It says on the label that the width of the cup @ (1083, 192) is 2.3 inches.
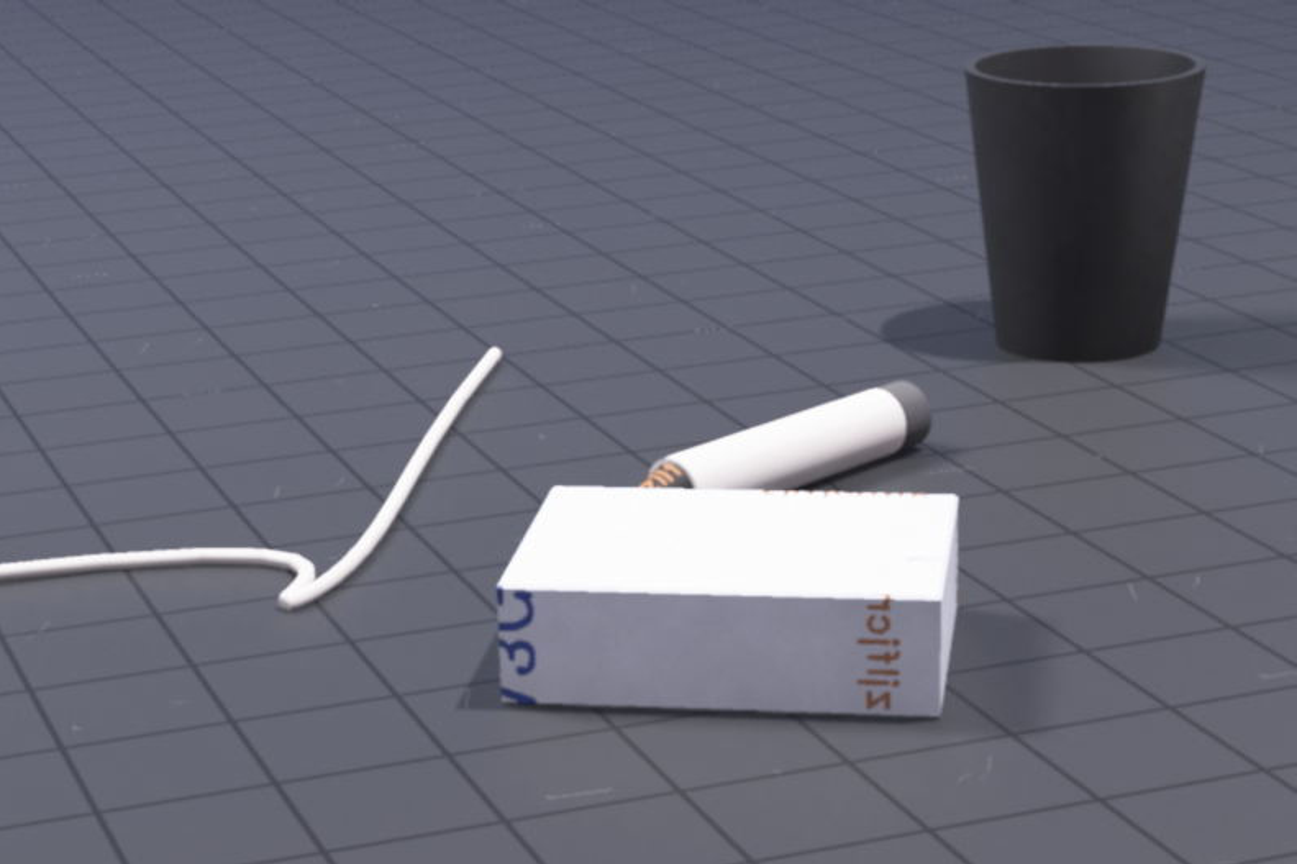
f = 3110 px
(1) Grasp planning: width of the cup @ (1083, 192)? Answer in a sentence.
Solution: For the cup @ (1083, 192), the width is 2.3 inches.
